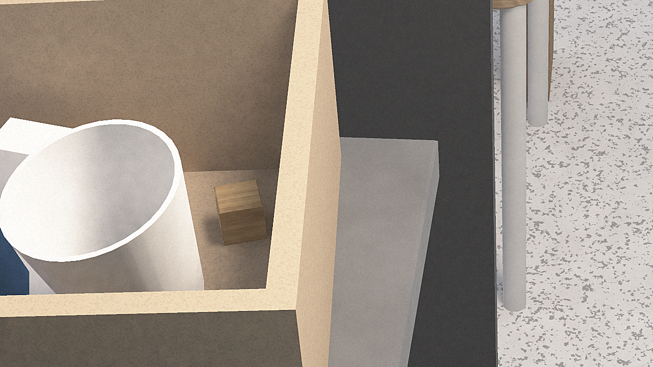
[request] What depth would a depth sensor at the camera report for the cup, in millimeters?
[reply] 789 mm
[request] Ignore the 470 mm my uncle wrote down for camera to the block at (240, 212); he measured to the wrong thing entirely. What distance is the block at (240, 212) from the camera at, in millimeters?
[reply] 858 mm
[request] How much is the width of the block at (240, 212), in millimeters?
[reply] 24 mm
